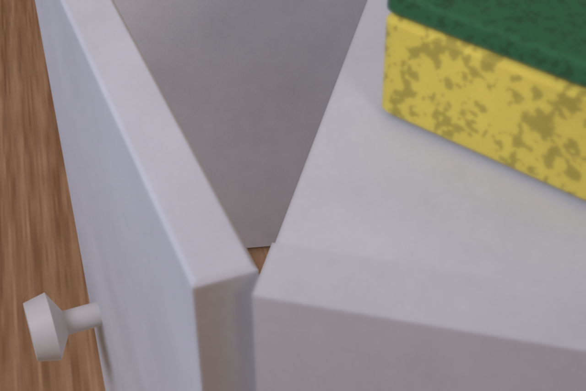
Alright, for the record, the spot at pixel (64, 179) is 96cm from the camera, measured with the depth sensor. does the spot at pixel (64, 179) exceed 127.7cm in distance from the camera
No
